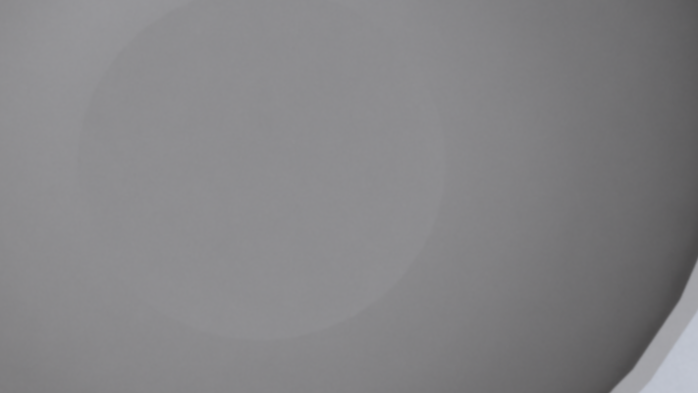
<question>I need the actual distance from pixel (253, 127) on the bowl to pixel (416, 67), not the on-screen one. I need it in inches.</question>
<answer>Close to 1.1 inches.</answer>
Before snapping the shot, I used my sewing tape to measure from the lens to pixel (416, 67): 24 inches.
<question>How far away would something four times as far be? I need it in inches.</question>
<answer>That would be 96 inches.</answer>
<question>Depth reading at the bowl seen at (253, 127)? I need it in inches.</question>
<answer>23.9 inches from the camera.</answer>
